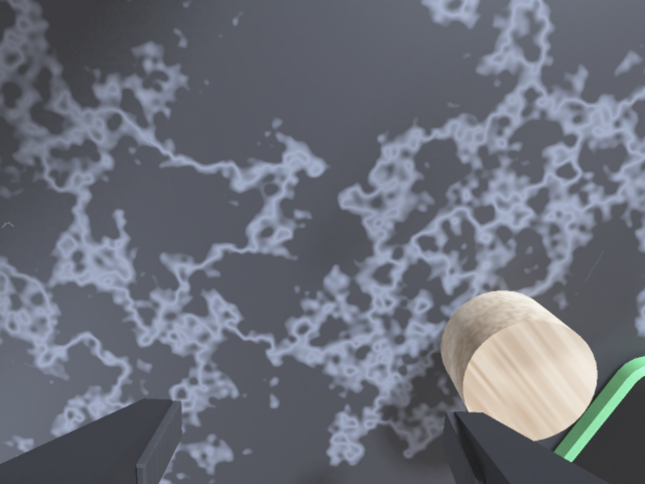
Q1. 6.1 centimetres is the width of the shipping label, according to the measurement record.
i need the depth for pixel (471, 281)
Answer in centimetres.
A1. About 15.4 centimetres.

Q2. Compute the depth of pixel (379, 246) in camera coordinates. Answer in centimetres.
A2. Roughly 15.1 centimetres.

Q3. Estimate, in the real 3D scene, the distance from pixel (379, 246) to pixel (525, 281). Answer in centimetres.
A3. Roughly 5 centimetres in a straight line.

